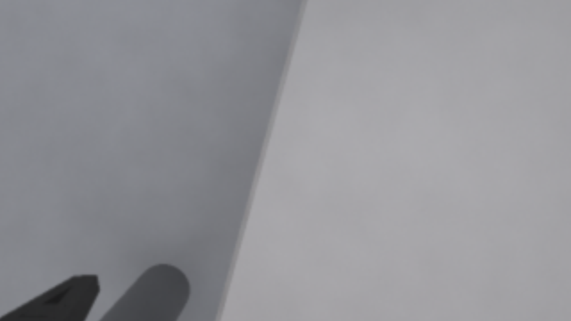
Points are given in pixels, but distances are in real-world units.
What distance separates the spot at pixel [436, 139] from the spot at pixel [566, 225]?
6 centimetres.

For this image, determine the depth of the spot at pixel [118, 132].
92.7 centimetres.

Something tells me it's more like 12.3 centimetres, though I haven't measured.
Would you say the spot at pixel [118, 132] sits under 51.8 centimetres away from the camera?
Nope.

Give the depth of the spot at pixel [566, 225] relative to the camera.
19.9 centimetres.

